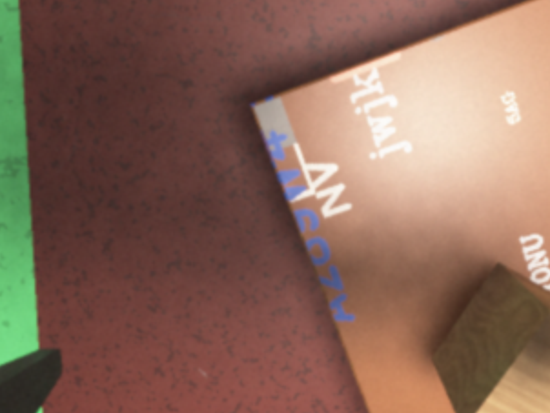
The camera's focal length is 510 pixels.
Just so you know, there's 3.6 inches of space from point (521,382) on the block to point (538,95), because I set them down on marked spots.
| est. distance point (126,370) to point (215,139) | 4.8 inches. |
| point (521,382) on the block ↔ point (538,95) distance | 3.6 inches. |
